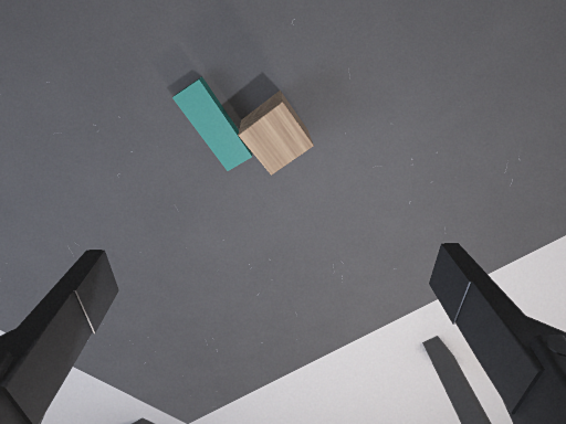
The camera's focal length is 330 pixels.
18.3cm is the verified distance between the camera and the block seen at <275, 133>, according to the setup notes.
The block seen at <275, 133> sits 18.3cm from the camera.
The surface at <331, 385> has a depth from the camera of 153.5cm.
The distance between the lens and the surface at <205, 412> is 38.8cm.
